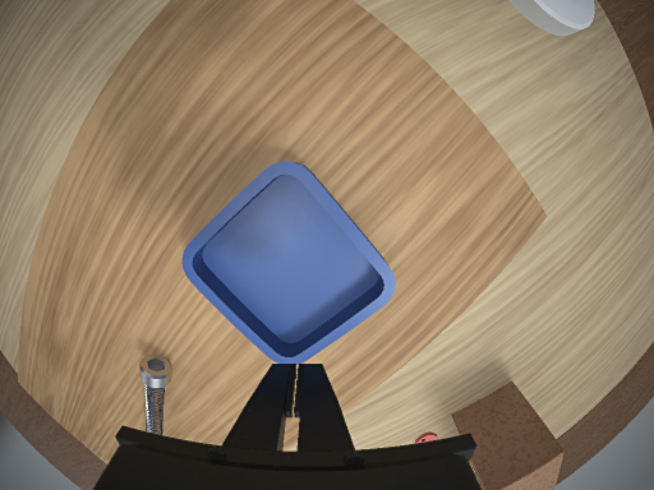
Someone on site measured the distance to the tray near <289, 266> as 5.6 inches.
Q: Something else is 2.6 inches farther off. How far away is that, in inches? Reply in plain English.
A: It works out to 8.2 inches.
